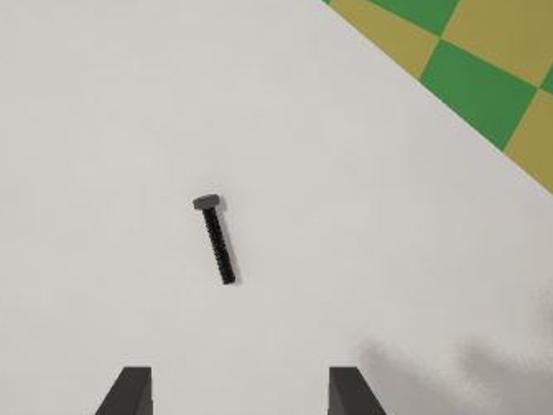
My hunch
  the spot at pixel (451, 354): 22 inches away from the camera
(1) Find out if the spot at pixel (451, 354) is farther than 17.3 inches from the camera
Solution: No
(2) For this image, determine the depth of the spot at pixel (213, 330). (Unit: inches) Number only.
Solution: 12.4
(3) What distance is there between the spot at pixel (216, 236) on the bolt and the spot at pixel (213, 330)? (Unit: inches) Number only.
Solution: 2.3
